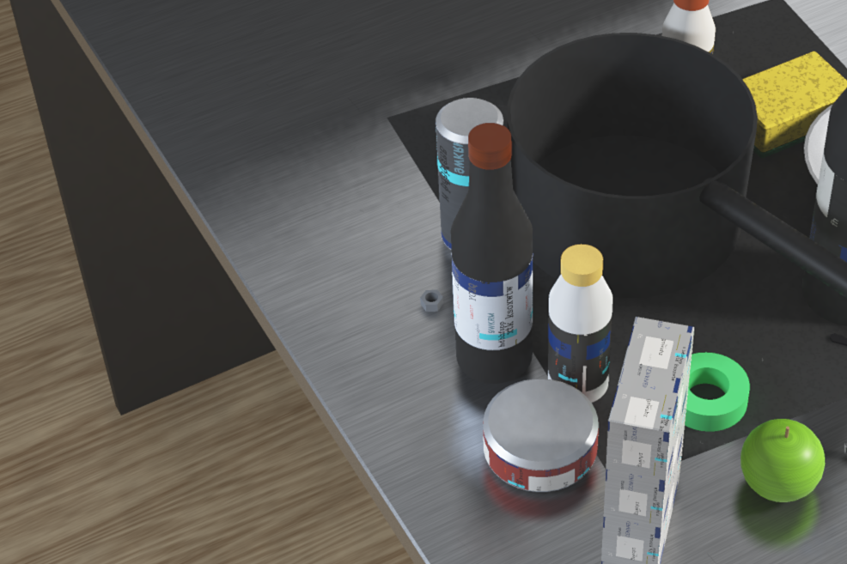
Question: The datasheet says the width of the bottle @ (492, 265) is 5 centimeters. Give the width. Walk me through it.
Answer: Real size = 5.0 cm (your figure)
No estimate is needed, so the answer is 5.0 cm.
